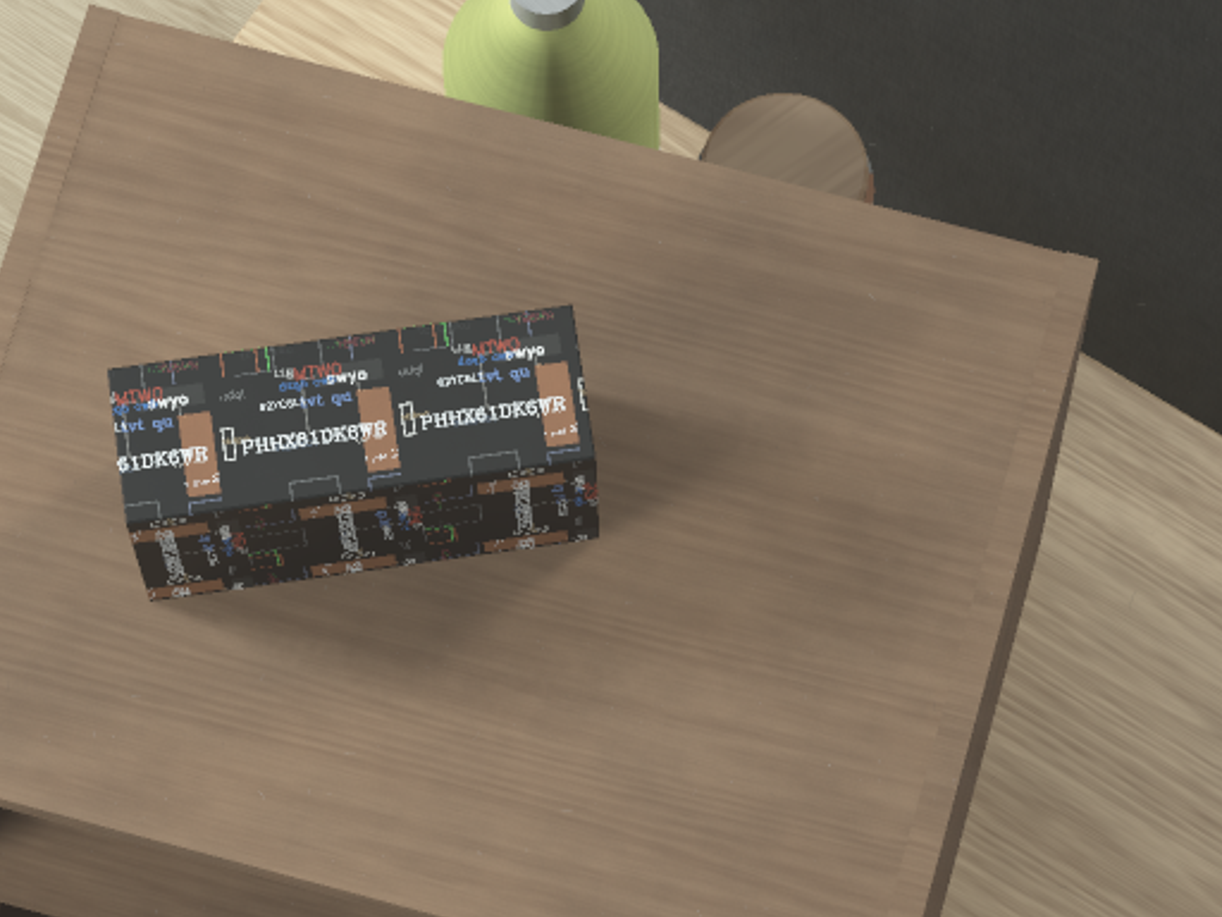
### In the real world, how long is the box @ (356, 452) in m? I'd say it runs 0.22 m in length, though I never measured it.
0.17 m

